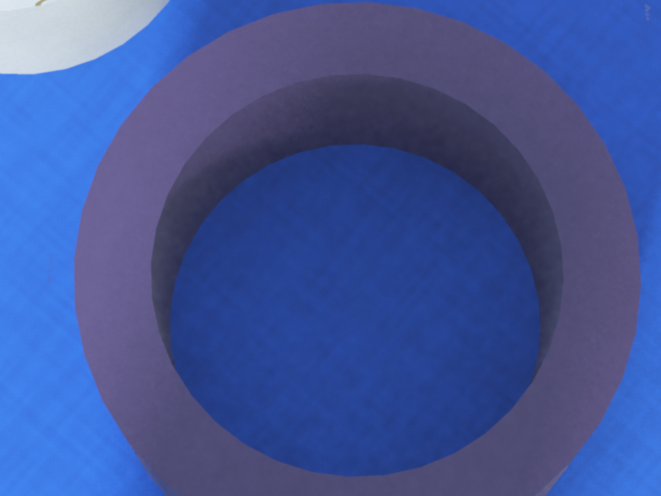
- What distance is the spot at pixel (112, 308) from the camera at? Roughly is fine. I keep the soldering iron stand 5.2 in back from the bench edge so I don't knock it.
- 16 in.
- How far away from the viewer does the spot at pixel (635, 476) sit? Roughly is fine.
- 18 in.
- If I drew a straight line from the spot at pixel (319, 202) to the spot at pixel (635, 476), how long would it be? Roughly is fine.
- 3 in.
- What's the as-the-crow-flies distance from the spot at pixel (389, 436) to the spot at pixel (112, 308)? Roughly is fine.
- 3 in.
